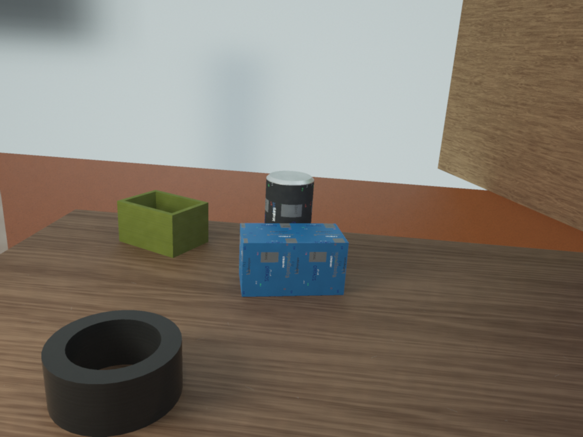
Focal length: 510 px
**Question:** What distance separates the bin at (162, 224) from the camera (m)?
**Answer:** 0.706

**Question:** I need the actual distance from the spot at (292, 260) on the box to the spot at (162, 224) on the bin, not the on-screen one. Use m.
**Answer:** 0.211

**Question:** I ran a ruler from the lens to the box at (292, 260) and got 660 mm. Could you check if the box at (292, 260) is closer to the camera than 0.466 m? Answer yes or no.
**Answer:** no

